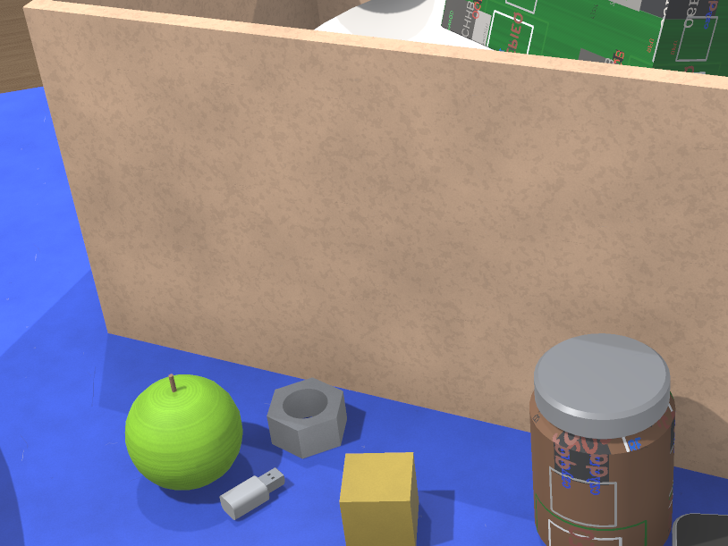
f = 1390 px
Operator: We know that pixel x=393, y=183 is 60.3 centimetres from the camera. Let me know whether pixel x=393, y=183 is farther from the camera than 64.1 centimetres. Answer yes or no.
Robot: no
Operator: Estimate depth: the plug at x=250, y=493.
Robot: about 62.3 centimetres
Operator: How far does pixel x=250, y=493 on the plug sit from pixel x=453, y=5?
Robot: about 25.1 centimetres
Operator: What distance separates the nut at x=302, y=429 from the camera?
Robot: about 64.3 centimetres
